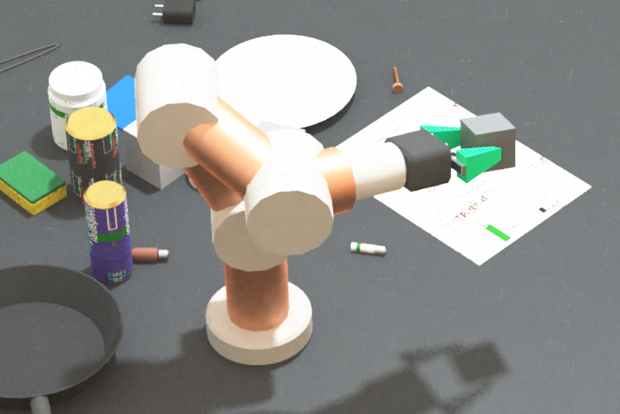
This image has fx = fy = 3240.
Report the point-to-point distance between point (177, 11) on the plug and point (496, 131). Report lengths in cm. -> ~80 centimeters
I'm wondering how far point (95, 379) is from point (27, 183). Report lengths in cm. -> ~37 centimeters
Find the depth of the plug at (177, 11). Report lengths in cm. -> ~449 centimeters
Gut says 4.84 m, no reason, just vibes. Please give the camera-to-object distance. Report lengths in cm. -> ~449 centimeters
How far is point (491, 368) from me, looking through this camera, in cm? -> ~397 centimeters
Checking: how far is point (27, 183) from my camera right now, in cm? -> ~422 centimeters
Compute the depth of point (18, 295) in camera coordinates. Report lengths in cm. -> ~408 centimeters
